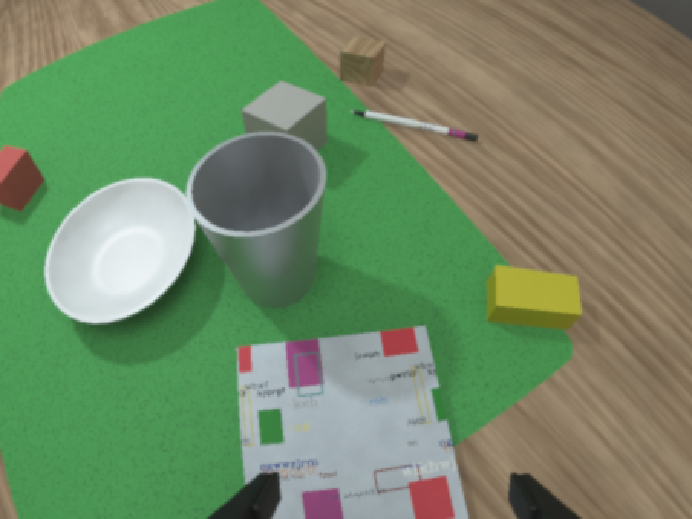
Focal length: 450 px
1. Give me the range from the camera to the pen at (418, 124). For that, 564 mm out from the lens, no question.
564 mm
